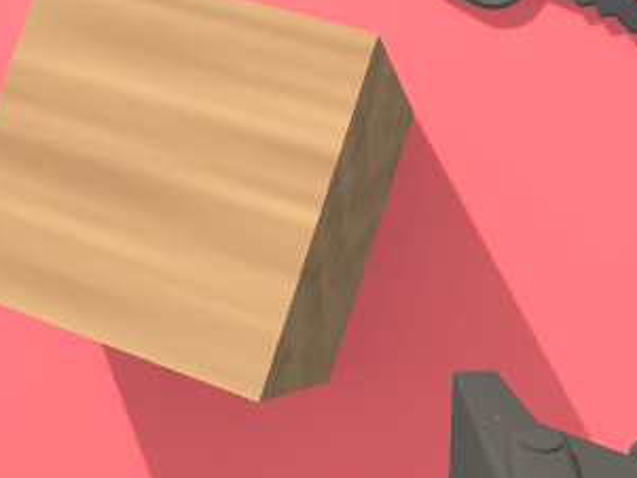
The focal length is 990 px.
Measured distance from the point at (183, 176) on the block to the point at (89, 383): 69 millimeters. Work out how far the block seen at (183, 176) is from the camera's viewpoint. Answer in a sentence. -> That's 134 millimeters.
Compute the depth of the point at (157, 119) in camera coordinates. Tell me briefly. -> Depth: 135 millimeters.
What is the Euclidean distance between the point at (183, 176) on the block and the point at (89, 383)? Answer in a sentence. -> No need to estimate: it's 69 millimeters.
